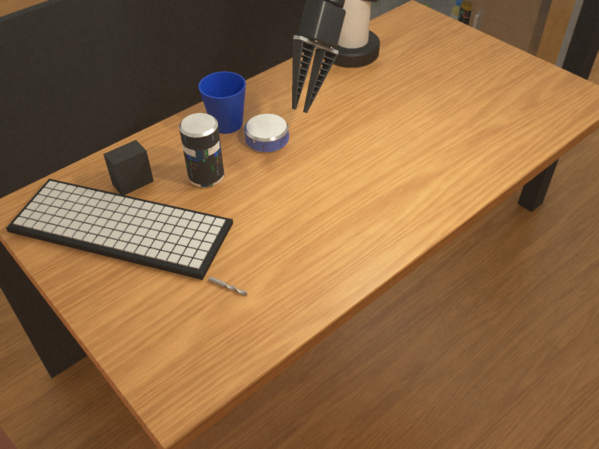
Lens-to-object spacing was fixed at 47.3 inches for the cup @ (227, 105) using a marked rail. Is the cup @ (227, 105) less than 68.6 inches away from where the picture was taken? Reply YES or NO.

YES

